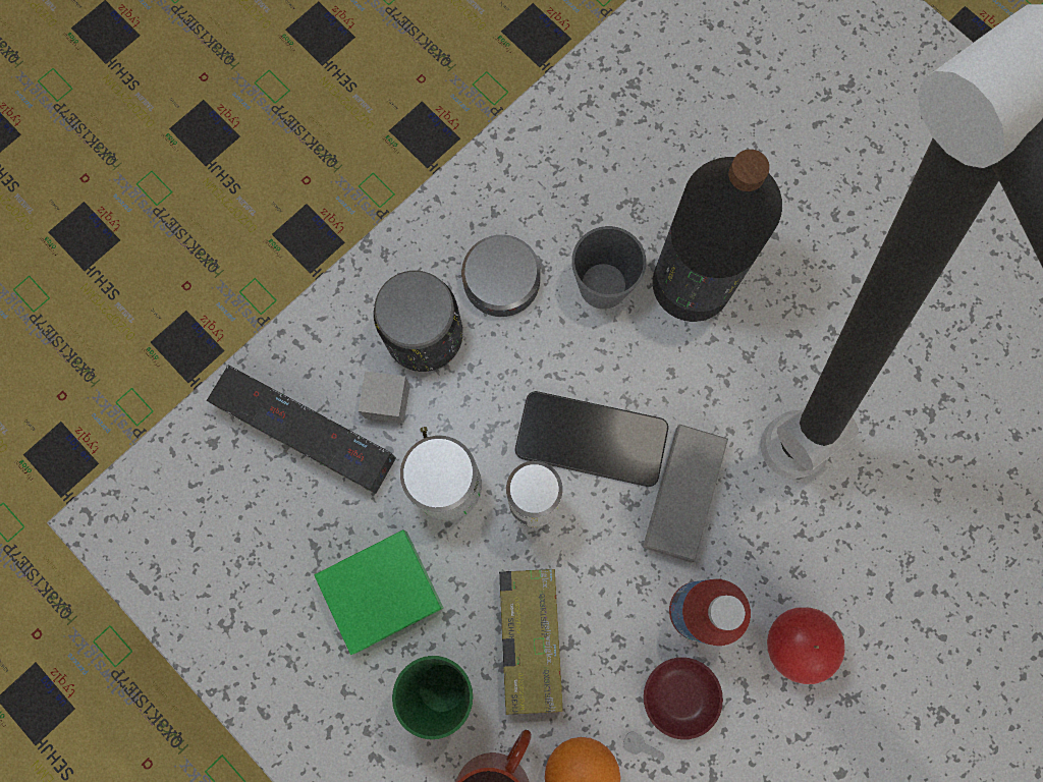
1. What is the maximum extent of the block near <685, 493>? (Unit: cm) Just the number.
13.3
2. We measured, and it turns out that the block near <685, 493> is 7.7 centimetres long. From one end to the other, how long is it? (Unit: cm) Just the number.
7.7
